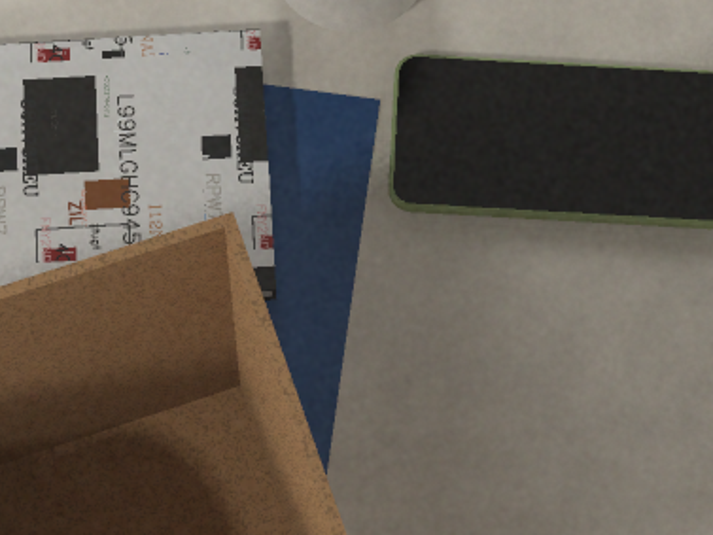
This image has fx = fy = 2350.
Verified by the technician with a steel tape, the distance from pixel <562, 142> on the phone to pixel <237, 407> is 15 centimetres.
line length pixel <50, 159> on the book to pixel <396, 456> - 16 centimetres
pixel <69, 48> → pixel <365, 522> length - 20 centimetres
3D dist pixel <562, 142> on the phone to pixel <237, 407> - 15 centimetres
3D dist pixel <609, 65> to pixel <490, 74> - 4.3 centimetres
